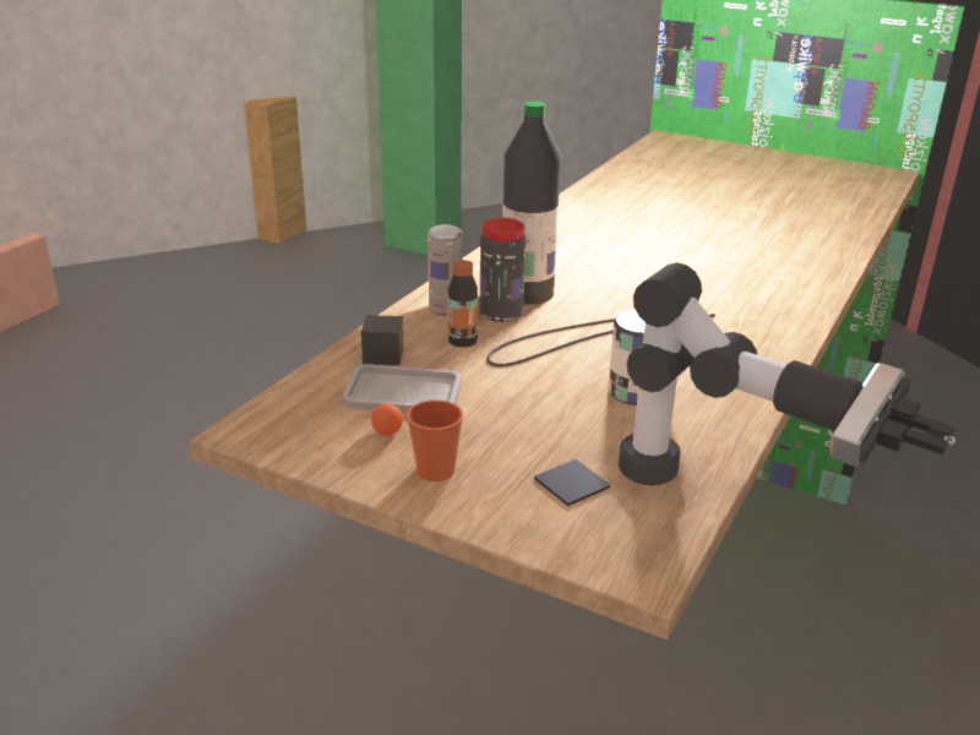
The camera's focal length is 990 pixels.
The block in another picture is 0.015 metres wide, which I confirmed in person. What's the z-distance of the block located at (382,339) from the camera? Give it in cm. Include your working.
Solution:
Real size ≈ 5.9 cm
Edge pixels: (361, 340), (403, 340)
Size in the image = 403 - 361 = 42 px
Depth = focal length * real size / size in the image = 990 * 5.9 / 42 = 139.1 cm
